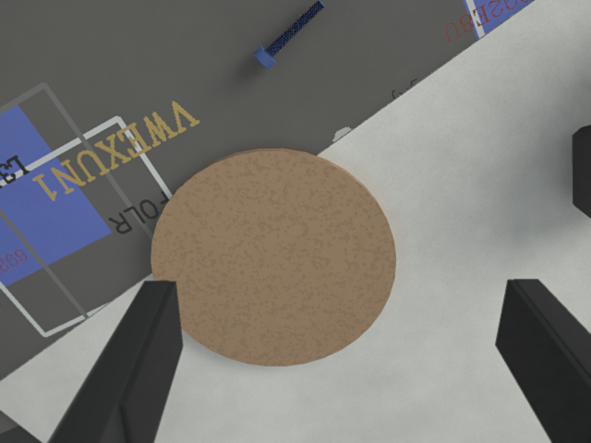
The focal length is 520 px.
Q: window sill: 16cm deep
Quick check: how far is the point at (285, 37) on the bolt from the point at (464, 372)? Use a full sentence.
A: Between the point at (285, 37) on the bolt and the point at (464, 372), the distance is 16.5cm.
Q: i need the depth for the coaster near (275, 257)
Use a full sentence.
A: The camera sees the coaster near (275, 257) at a depth of 20.6cm.
